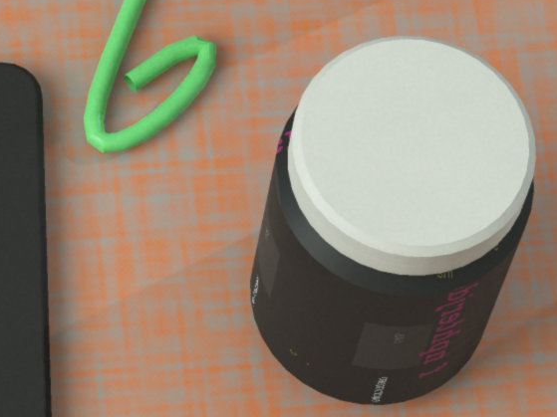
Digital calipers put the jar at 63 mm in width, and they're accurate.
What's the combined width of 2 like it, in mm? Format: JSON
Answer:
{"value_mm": 126}
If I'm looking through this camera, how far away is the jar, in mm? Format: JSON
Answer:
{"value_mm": 723}
